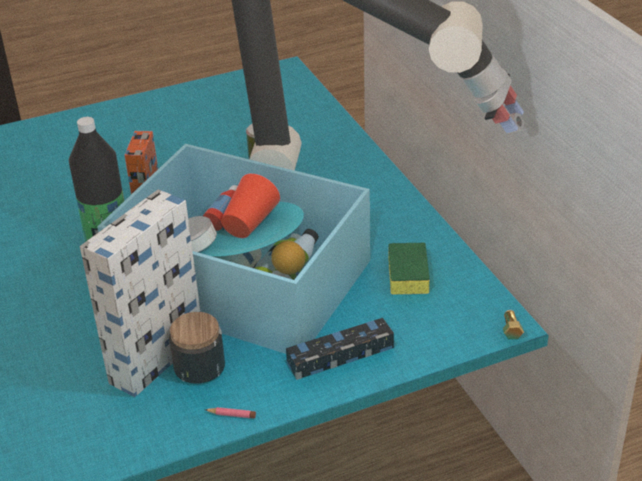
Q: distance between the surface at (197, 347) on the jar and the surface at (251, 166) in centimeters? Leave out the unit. 44
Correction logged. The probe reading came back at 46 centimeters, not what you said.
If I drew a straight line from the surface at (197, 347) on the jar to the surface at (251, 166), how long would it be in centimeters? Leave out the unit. 46
